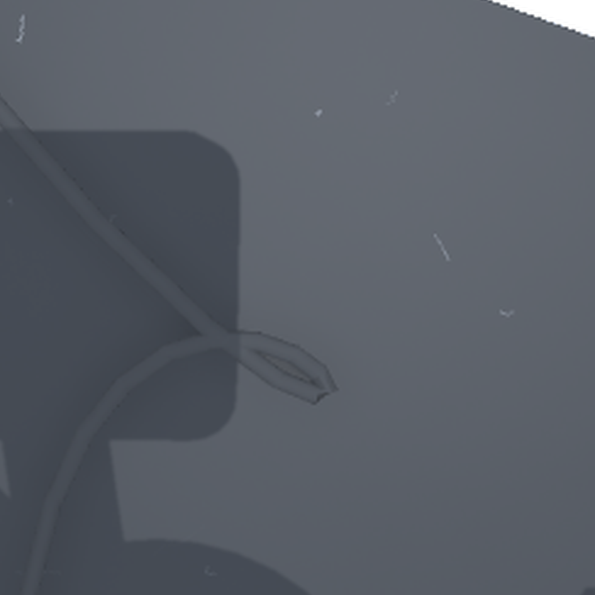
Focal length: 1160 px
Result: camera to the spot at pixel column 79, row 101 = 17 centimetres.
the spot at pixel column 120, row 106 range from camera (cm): 17
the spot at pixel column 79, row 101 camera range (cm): 17
